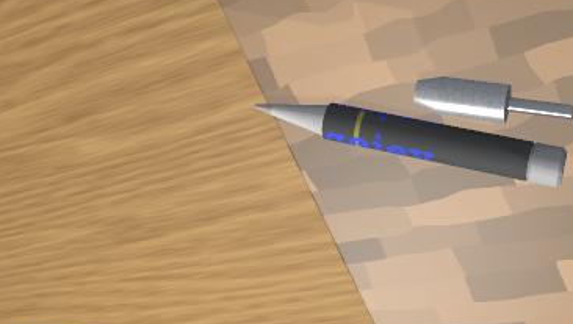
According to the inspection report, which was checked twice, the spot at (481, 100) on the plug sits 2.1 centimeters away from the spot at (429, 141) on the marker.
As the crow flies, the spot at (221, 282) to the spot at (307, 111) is 102.4 centimeters.
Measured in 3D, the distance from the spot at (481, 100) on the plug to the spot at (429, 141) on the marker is 2.1 centimeters.
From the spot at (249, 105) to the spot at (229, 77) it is 4.4 centimeters.
